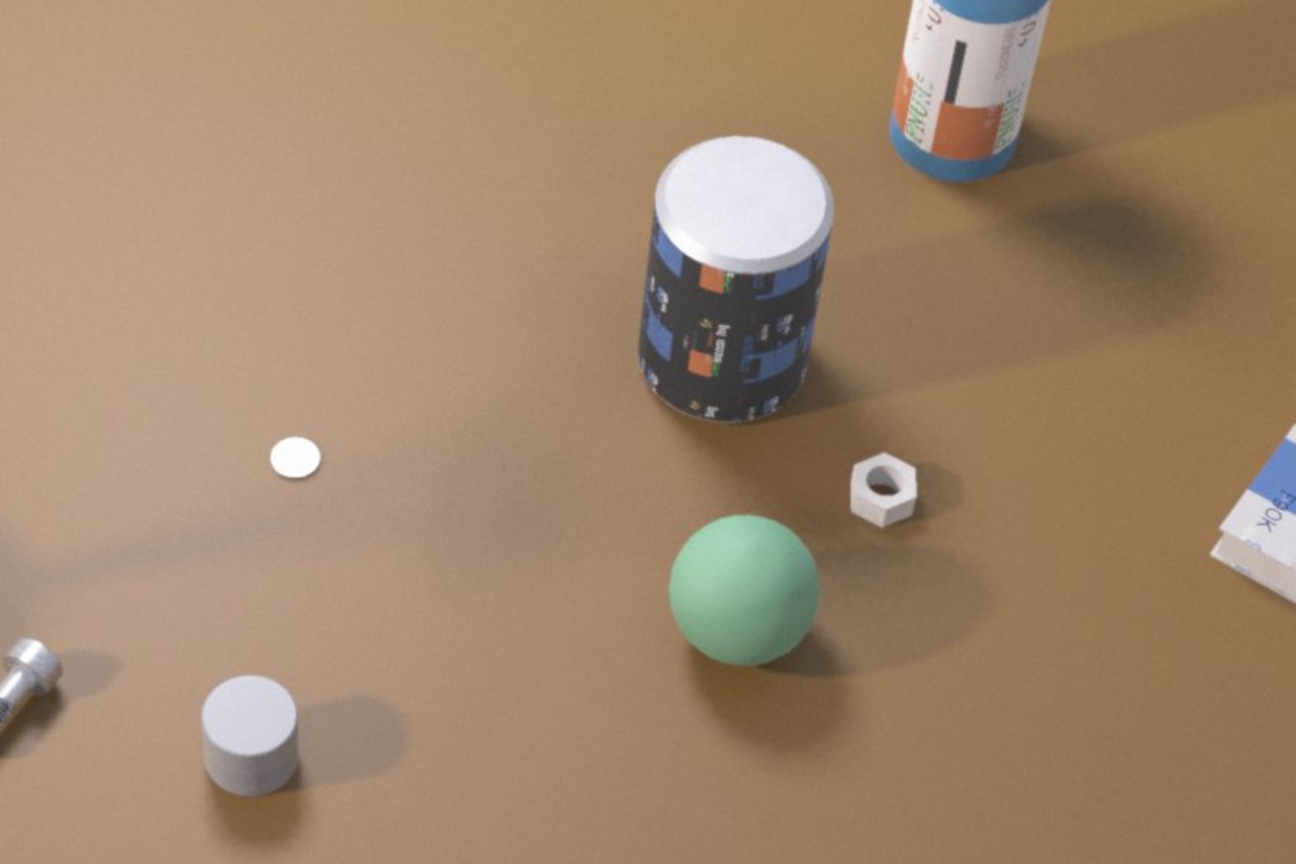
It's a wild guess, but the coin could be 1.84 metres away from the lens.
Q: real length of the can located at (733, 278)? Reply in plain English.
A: It's 0.12 metres long.
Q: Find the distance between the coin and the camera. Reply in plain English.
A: Close to 1.45 metres.
